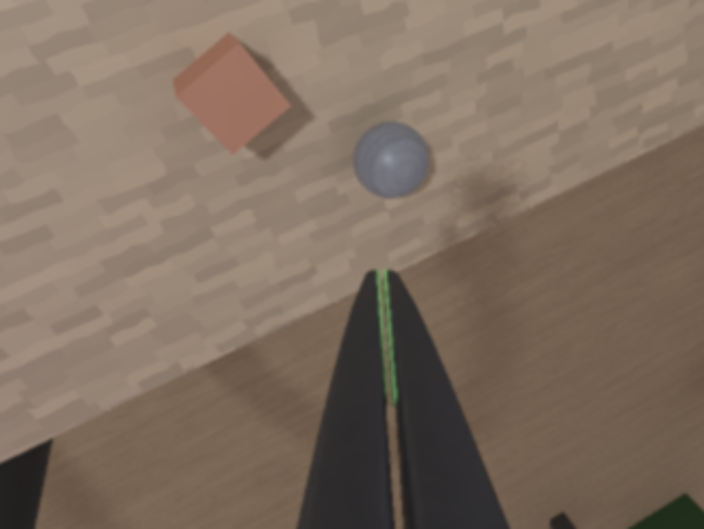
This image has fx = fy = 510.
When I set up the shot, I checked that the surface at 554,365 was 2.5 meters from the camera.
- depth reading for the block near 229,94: 0.38 meters.
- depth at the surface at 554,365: 2.5 meters.
